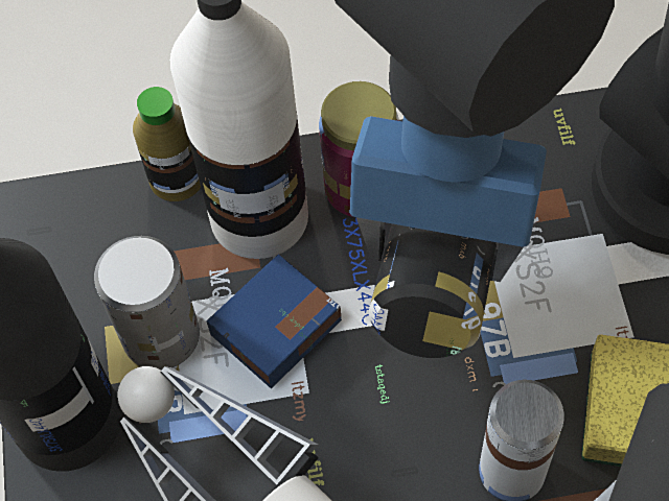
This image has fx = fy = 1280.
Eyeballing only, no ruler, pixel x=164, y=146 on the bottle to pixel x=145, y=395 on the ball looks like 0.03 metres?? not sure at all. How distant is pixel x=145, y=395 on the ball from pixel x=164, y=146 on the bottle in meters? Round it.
approx. 0.27 metres
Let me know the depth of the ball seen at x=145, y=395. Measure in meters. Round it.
approx. 0.89 metres
